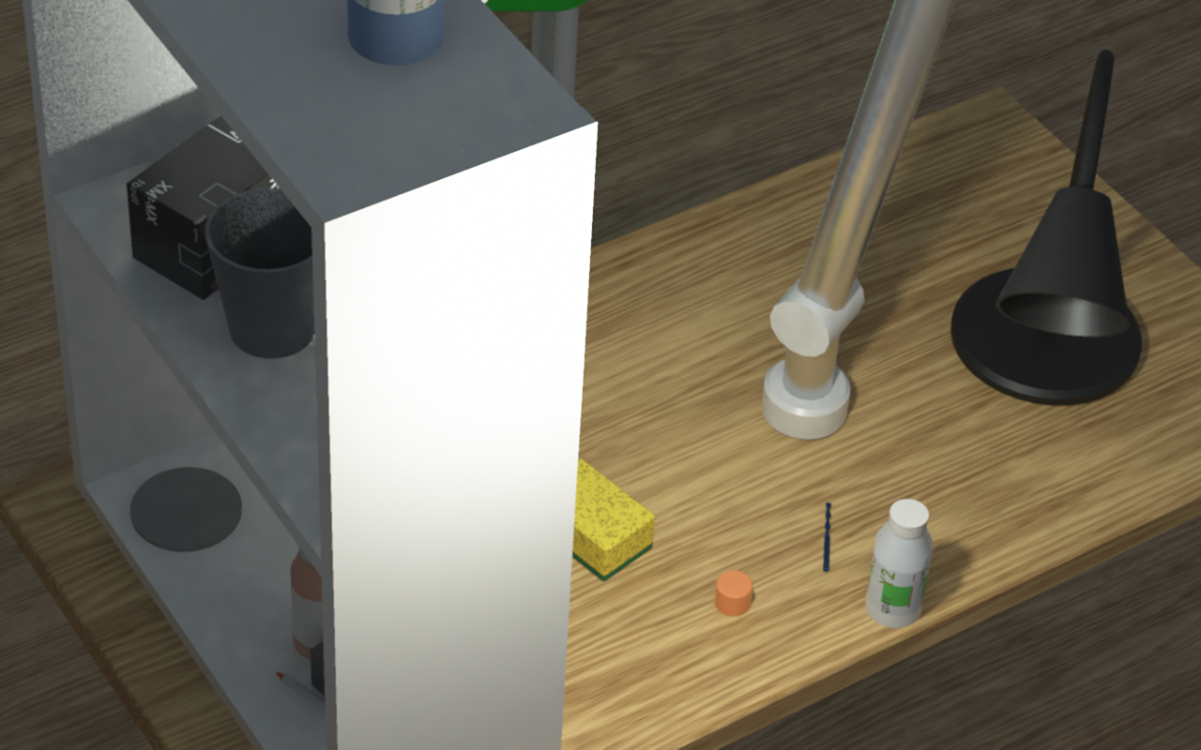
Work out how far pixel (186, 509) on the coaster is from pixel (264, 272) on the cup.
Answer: 0.44 meters
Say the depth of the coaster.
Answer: 2.48 meters
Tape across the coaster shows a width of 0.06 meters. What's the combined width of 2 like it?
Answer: 0.12 meters
